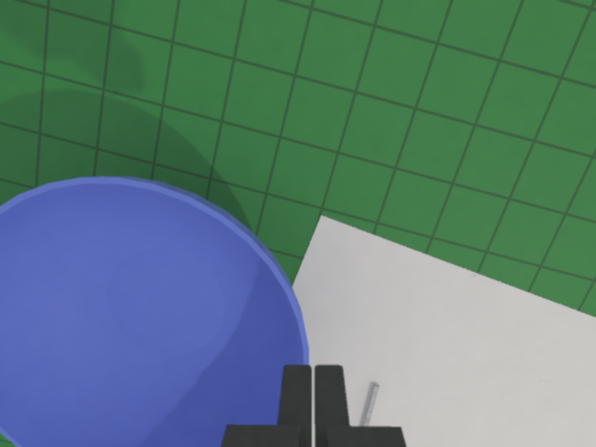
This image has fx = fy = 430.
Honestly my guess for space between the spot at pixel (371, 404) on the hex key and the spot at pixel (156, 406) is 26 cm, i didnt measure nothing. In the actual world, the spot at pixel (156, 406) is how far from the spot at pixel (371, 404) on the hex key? 14.7 cm
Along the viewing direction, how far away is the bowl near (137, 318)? 29 cm
